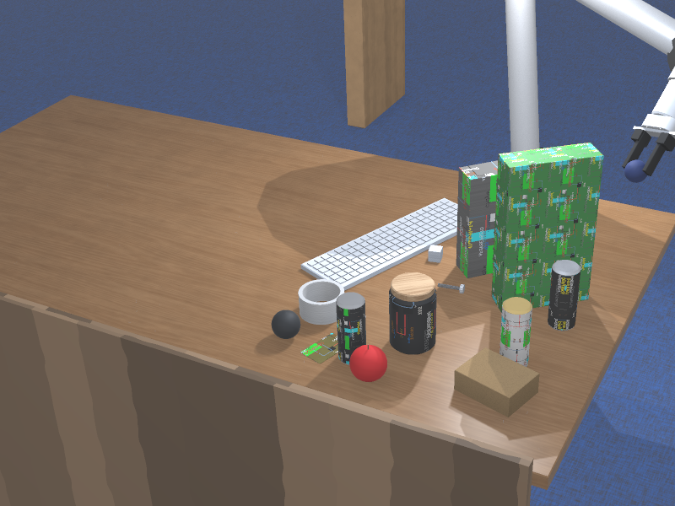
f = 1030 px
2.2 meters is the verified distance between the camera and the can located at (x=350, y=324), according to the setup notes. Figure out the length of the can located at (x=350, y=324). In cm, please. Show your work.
Depth: about 220.0 cm (your figure)
Opposite edges: (350, 292), (352, 352)
Size in the image = sqrt((352 - 350)^2 + (352 - 292)^2) = 60 px
Actual size = depth * size in the image / focal length = 220.0 * 60 / 1030 = 12.8 cm
